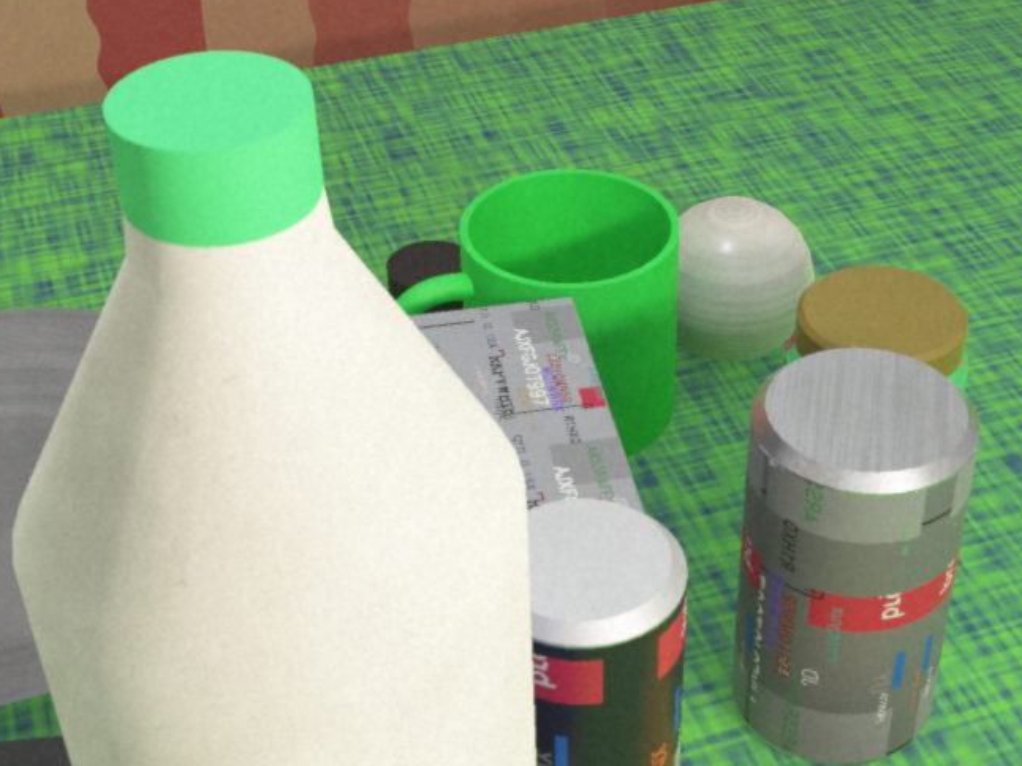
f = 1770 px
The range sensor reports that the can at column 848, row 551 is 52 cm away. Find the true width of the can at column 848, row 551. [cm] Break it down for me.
Depth = 52.0 cm (from the question)
Endpoints: (743, 539), (954, 574)
Size in the image = sqrt((954 - 743)^2 + (574 - 539)^2) = 214 px
Real size = depth * size in the image / focal length = 52.0 * 214 / 1770 = 6.3 cm
